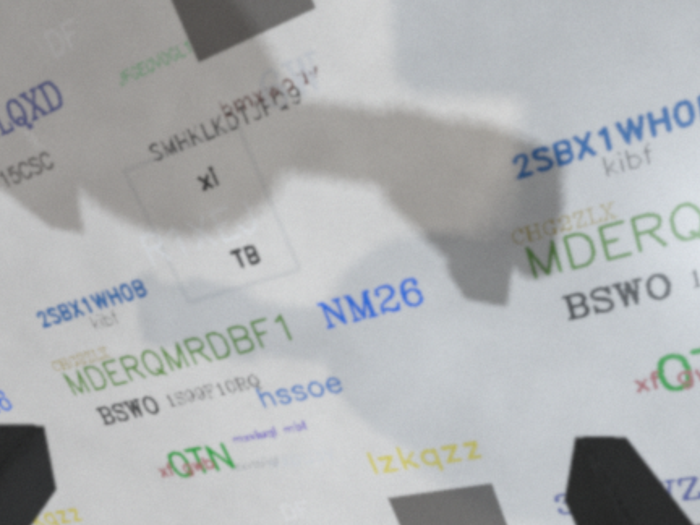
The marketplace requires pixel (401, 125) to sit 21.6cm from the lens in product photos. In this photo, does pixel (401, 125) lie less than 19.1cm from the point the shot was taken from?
Yes.

